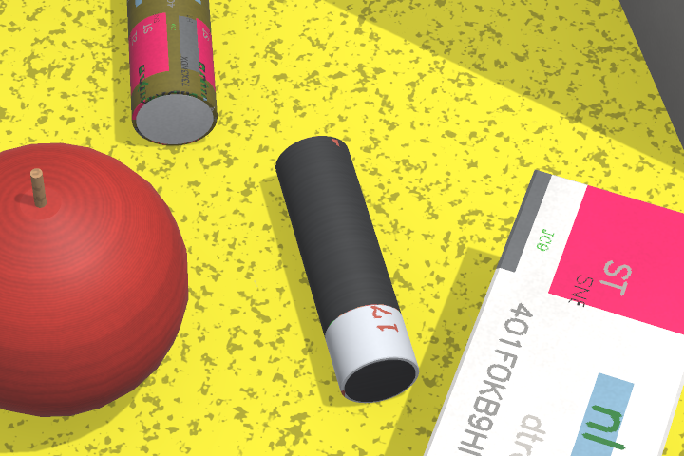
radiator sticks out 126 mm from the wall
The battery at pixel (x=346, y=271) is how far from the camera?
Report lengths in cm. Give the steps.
Physical span ≈ 6.7 cm
Endpoints: (305, 139), (385, 399)
Span in pixels = √((385 − 305)² + (399 − 139)²) = 272 px
Focal length ≈ 2040 px
Depth = focal length × physical span / span in pixels = 2040 × 6.7 / 272 = 50.2 cm
